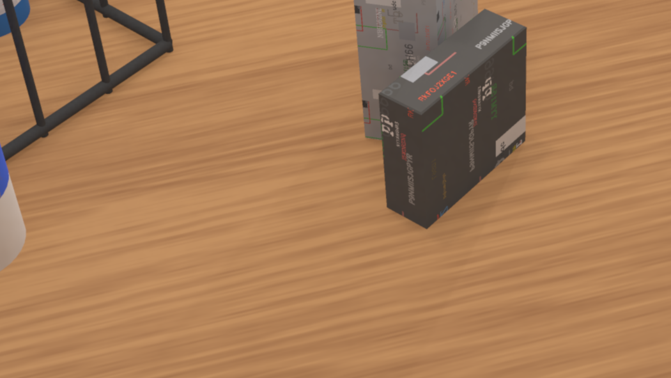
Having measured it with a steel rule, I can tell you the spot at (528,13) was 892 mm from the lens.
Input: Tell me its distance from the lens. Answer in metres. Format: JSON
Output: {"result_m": 0.892}
